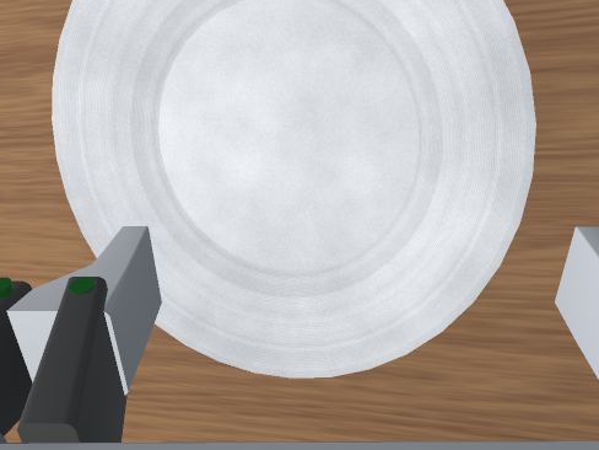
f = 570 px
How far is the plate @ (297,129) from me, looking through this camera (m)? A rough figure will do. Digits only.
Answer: 0.22
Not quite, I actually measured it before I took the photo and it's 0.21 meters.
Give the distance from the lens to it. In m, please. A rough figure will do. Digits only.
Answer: 0.21
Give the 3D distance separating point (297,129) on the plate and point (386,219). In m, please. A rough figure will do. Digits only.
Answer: 0.05
